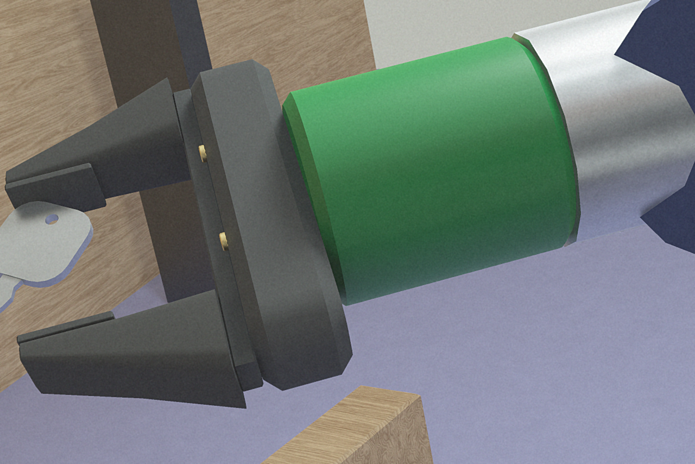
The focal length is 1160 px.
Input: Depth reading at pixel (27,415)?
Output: 272 centimetres
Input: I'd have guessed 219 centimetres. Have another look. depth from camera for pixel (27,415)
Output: 272 centimetres
